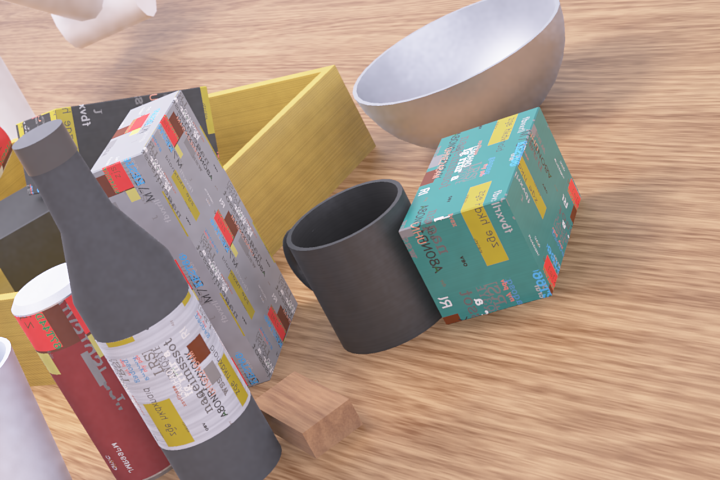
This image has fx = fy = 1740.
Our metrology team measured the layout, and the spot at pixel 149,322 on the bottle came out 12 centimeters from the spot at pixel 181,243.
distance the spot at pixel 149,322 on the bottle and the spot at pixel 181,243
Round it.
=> It's 12 centimeters.
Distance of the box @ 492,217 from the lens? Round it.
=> The depth is 97 centimeters.
